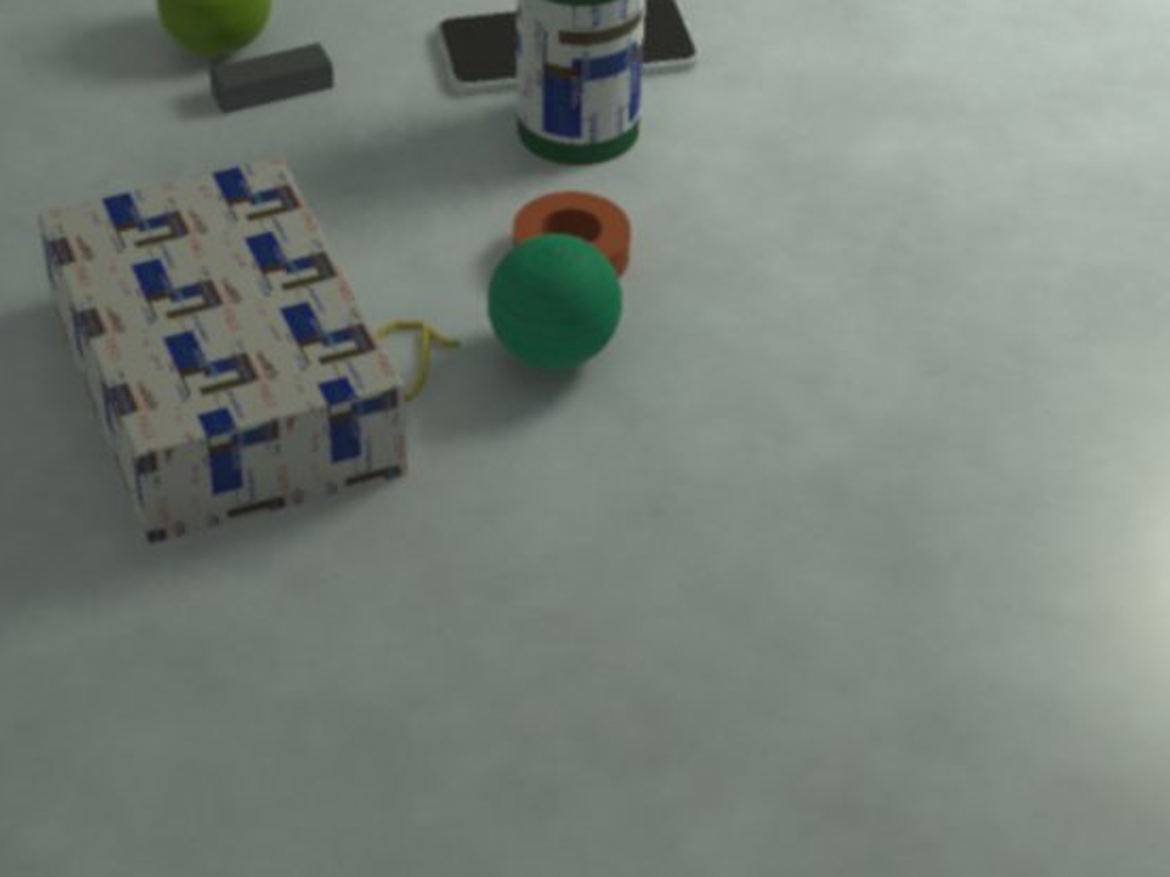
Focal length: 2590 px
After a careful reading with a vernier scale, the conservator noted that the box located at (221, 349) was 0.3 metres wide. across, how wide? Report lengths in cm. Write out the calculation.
Actual size = 30.0 cm (from the question)
No estimate is needed, so the answer is 30.0 cm.
